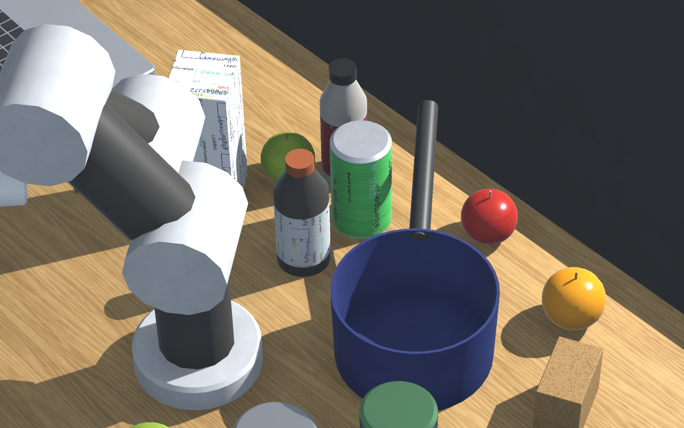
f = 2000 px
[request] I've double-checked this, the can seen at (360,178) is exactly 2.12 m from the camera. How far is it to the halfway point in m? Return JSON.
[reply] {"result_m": 1.06}
